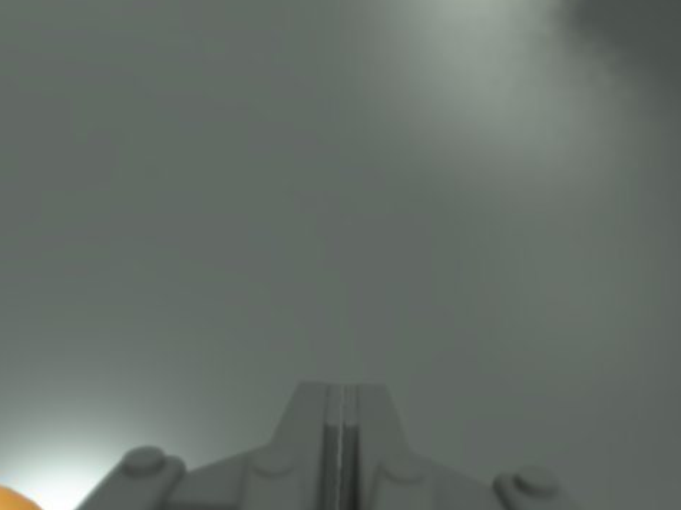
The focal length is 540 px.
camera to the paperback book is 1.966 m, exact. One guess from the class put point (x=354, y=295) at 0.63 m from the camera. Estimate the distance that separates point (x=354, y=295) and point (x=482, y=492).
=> 0.086 m.
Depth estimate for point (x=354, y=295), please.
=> 0.148 m.
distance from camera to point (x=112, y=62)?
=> 0.177 m.
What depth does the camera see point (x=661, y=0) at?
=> 0.4 m.
